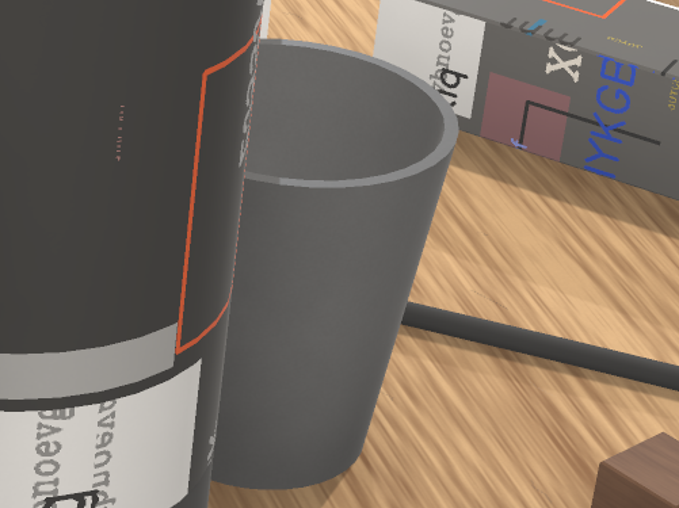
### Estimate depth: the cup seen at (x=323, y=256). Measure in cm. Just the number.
53.2

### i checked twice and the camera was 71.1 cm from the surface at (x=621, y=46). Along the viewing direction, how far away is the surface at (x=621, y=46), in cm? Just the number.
71.1

